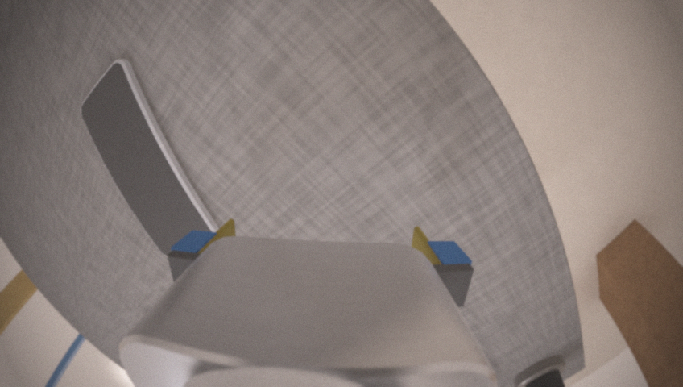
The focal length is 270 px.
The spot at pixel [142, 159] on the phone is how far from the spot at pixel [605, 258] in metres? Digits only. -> 1.871
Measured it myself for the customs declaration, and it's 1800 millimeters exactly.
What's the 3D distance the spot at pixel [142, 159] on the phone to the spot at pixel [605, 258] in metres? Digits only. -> 1.8
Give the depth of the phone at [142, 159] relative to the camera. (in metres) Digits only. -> 0.15
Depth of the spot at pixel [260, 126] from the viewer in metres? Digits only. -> 0.144
